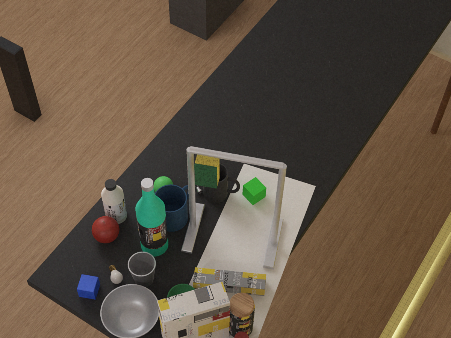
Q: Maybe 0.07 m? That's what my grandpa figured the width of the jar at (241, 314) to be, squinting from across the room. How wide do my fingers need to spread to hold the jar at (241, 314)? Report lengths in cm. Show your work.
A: Distance: about 188.7 cm
Endpoints: (230, 314), (254, 315)
Size in pixels = sqrt((254 - 230)^2 + (315 - 314)^2) = 24 px
Focal length: about 770 px
Real size = distance * size in pixels / focal length = 188.7 * 24 / 770 = 5.9 cm
